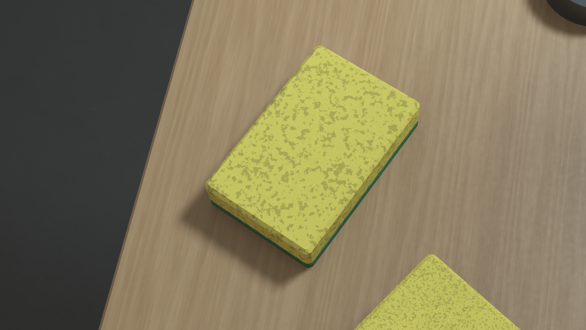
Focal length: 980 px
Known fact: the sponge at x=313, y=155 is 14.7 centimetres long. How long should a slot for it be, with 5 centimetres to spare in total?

19.7 centimetres

